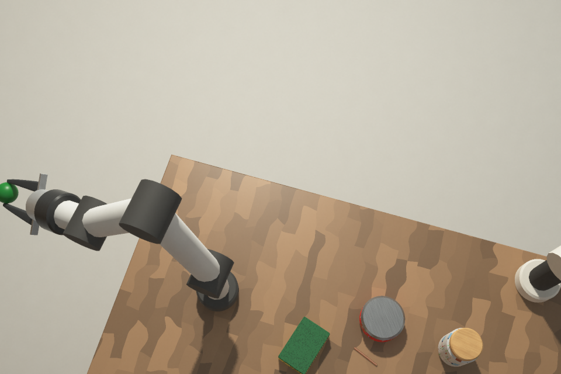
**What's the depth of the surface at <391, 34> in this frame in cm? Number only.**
248.7

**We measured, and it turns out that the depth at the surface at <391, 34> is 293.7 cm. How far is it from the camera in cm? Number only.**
293.7

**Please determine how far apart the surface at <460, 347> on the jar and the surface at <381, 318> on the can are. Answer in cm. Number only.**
18.3

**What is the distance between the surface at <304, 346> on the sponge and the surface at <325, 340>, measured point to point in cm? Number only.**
4.9

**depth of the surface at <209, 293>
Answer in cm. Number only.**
131.8

